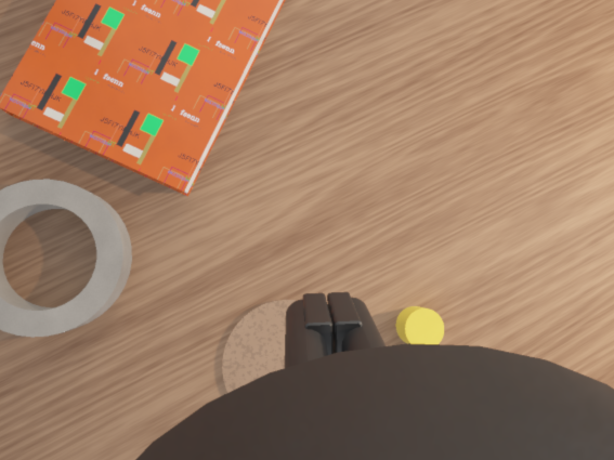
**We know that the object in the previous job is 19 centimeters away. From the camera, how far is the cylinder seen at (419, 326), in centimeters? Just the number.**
33.4

